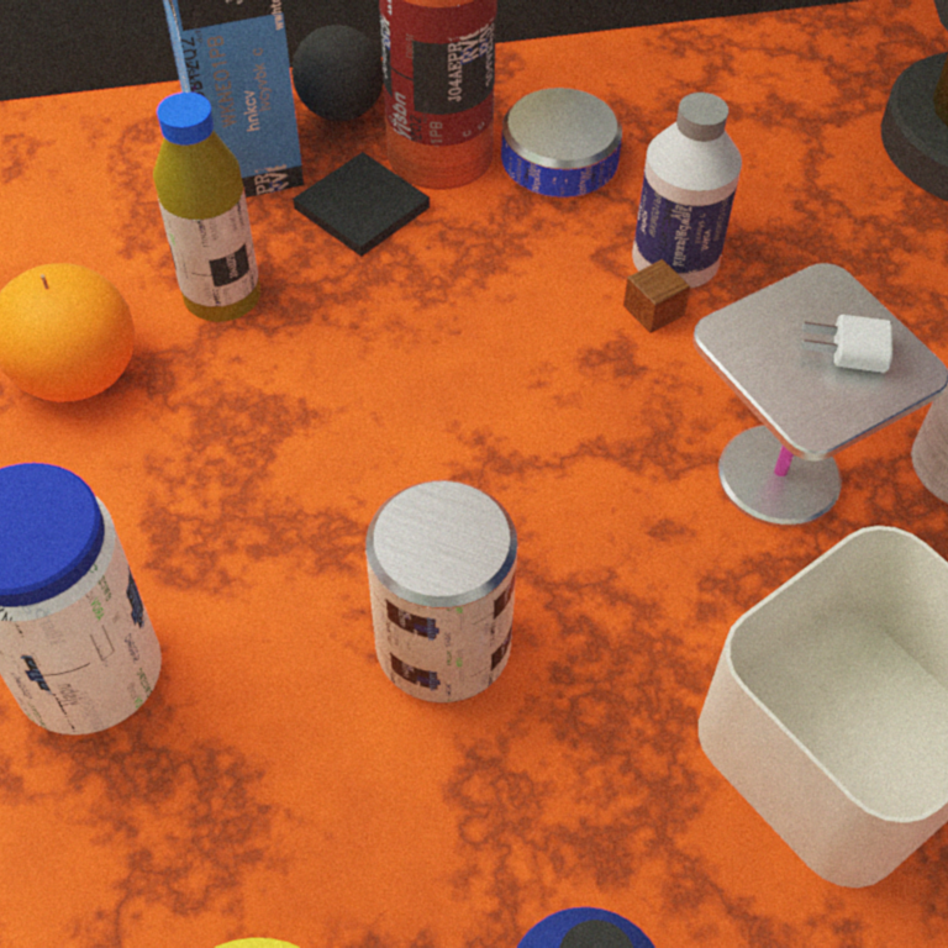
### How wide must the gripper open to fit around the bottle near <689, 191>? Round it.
My estimate is 6 cm.

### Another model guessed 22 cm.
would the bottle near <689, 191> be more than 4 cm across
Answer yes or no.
yes

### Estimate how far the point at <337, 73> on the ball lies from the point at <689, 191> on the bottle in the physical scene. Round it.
The distance is about 28 cm.

